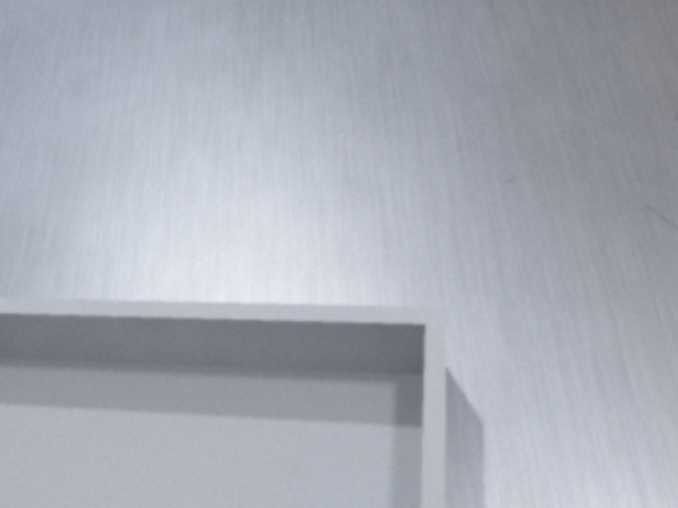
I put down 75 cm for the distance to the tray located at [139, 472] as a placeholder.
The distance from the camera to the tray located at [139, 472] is 20 cm.
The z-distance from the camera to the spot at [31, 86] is 29 cm.
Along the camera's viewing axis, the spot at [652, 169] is 24 cm out.
